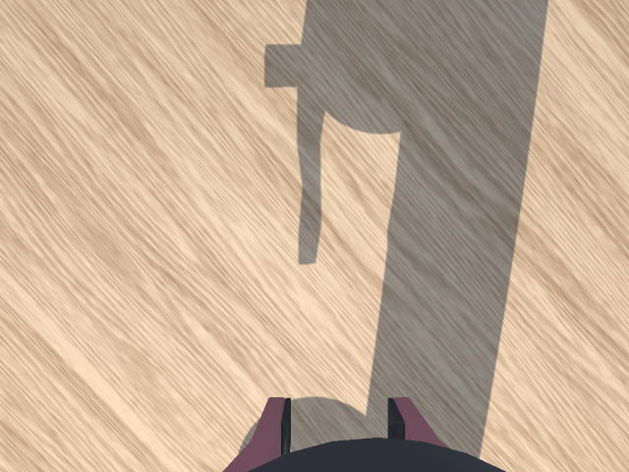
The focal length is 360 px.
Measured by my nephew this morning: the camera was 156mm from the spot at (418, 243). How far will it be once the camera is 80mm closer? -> Going by the figure you gave, it's 76mm.
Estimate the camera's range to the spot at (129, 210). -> The depth is 153mm.
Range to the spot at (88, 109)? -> 152mm from the camera.
